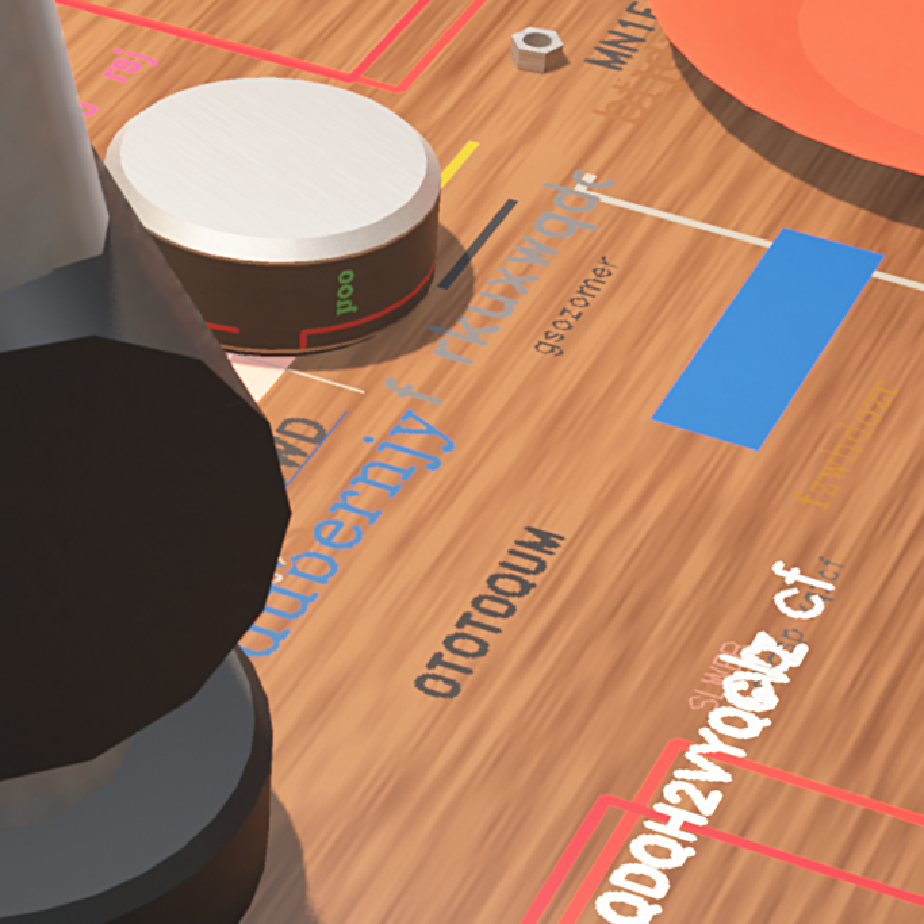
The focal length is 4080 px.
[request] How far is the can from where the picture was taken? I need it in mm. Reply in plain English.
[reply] The depth is 1004 millimetres.
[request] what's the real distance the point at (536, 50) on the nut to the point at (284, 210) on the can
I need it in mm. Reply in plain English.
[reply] approx 152 millimetres
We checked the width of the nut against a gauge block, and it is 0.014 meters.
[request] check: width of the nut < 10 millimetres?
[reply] No.
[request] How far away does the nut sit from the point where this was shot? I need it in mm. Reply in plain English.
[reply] 1131 millimetres from the camera.
